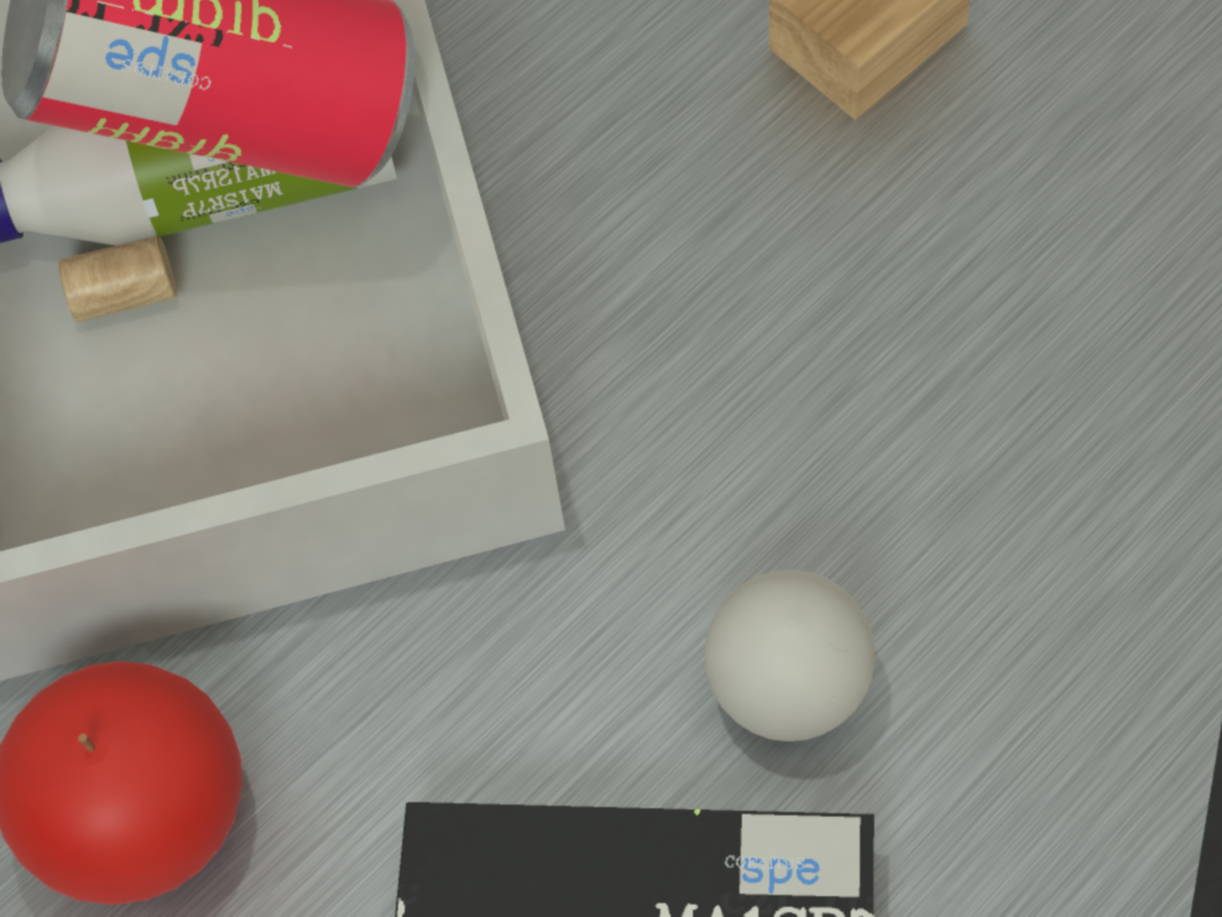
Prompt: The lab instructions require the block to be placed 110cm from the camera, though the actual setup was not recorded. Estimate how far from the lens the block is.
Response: 88.1cm

